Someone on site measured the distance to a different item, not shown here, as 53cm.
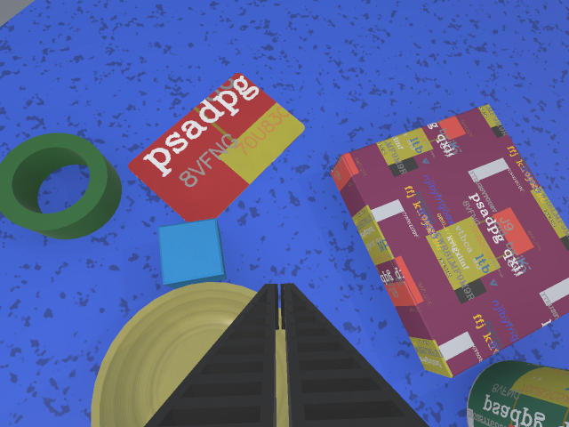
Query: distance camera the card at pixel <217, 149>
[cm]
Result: 18.1
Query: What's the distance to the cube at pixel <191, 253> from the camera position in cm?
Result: 14
